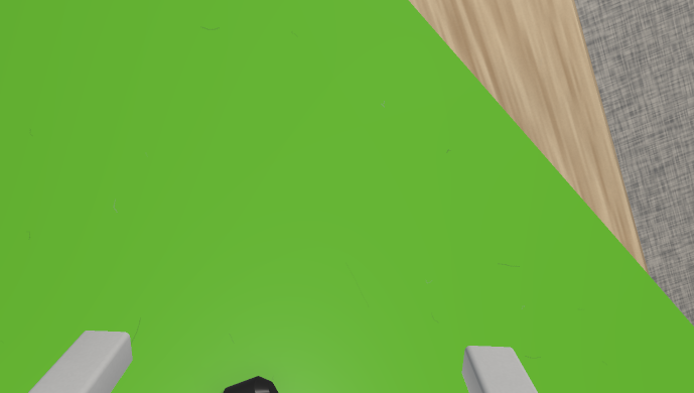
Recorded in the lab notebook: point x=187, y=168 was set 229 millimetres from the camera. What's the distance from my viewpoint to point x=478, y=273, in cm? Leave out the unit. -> 24.7
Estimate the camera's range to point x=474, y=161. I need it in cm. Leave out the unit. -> 22.8
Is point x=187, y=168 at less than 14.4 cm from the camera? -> no
